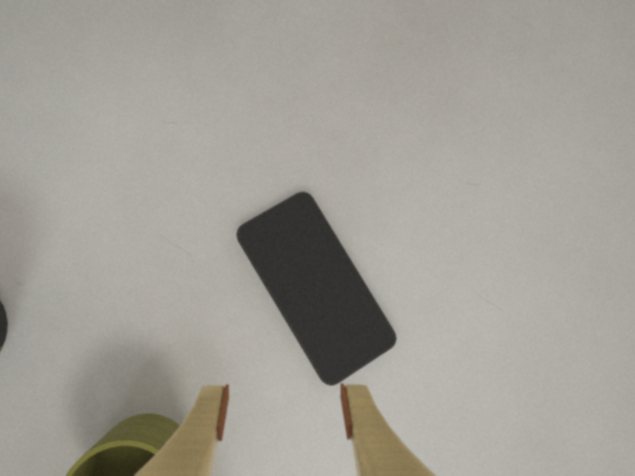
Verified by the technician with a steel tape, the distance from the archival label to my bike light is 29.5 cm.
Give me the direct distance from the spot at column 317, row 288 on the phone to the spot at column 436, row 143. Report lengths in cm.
16.6 cm.
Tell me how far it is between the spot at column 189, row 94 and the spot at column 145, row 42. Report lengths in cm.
5.7 cm.
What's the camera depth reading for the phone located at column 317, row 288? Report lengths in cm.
43.2 cm.
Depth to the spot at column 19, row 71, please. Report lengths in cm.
42.8 cm.
